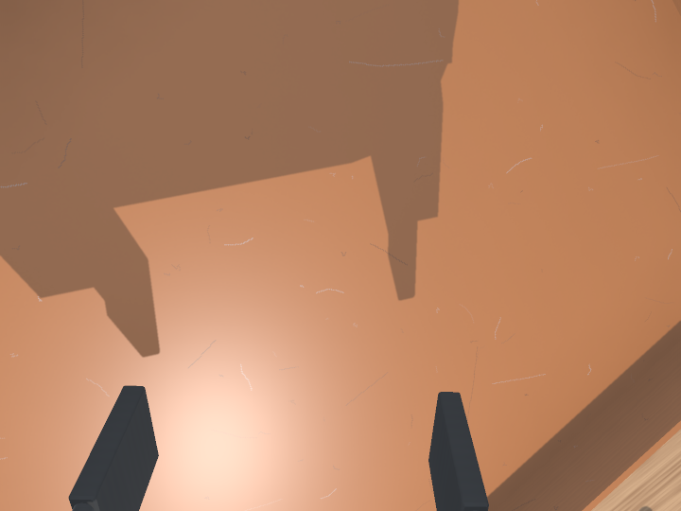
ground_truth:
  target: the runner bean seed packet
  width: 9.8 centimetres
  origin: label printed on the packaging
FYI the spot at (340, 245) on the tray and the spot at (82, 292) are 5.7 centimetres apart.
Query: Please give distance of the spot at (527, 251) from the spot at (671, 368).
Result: 5.8 centimetres
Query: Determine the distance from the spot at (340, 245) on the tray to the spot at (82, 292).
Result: 5.7 centimetres
